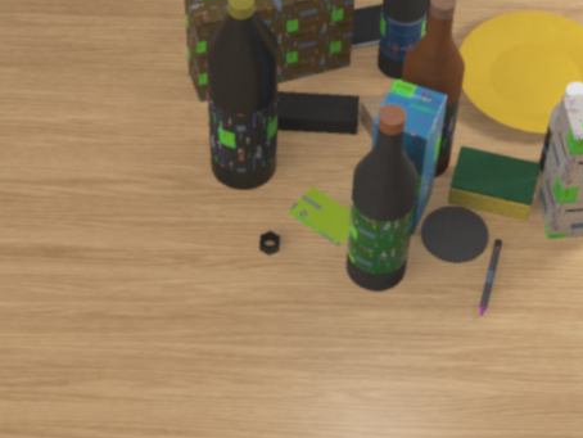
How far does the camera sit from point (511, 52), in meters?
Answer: 2.09 m
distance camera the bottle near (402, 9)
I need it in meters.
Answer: 1.95 m
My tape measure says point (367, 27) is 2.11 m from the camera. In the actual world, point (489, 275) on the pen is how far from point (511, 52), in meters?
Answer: 0.39 m
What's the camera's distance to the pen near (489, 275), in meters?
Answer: 1.86 m
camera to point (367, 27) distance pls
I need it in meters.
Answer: 2.11 m
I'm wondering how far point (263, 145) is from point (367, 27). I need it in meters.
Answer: 0.32 m
